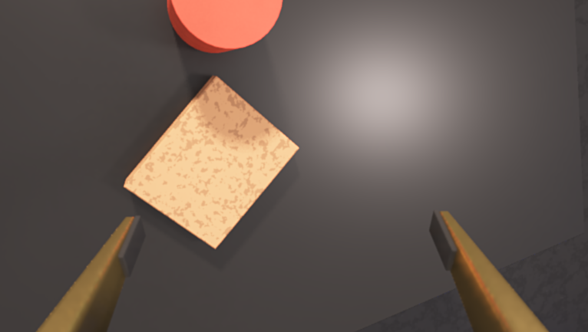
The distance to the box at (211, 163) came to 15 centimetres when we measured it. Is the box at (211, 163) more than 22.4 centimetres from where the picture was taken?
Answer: no
